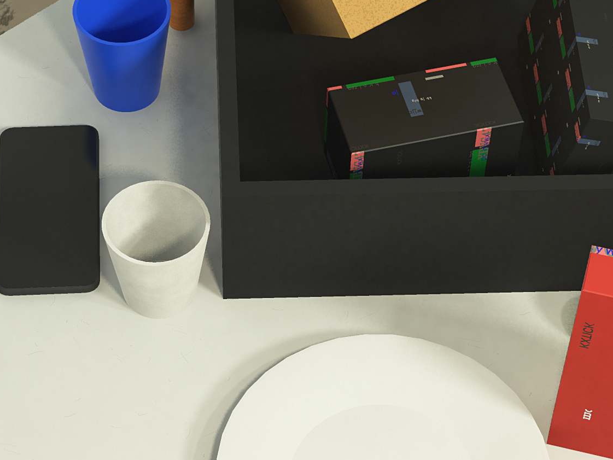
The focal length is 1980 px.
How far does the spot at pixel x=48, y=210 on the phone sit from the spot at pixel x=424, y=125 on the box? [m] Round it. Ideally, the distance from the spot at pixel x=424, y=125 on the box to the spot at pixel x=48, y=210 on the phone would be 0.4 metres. approx. 0.3 metres
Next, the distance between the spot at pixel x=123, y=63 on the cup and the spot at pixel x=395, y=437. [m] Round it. approx. 0.4 metres
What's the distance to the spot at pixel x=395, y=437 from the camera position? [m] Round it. approx. 1.4 metres
